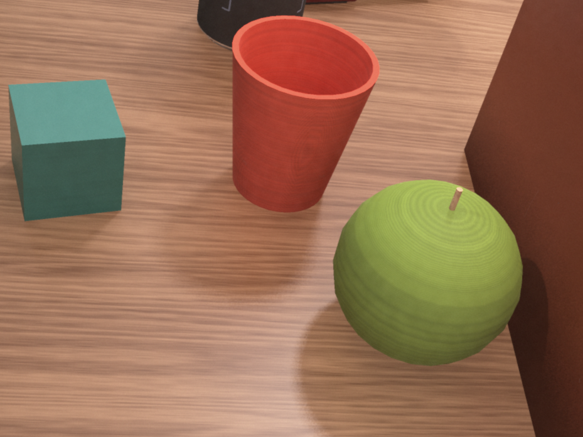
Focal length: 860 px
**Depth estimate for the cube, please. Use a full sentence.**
The cube is at a depth of 374 mm.

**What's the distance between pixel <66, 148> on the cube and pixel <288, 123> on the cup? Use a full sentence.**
A string stretched from pixel <66, 148> on the cube to pixel <288, 123> on the cup would measure 98 mm.

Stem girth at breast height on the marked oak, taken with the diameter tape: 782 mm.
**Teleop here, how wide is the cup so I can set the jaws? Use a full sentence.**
The width across the cup works out to 60 mm.

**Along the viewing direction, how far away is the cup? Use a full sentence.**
The z-distance from the camera to the cup is 383 mm.

